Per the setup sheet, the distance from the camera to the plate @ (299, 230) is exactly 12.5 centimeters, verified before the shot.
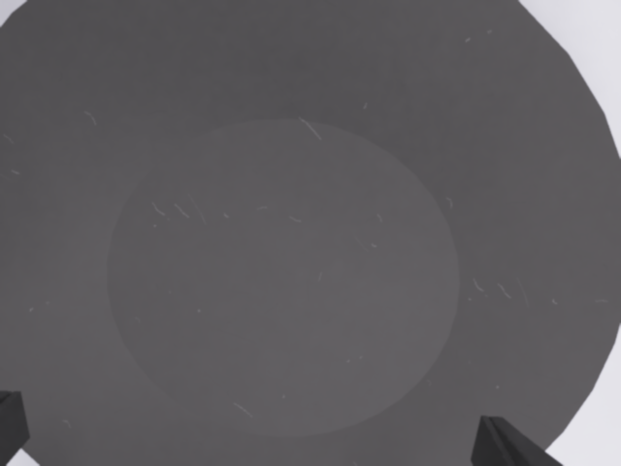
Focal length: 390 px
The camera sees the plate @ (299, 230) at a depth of 12.5 centimeters.
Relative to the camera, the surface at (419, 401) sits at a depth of 14.4 centimeters.
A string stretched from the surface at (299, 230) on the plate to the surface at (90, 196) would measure 6.4 centimeters.
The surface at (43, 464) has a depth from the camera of 13.8 centimeters.
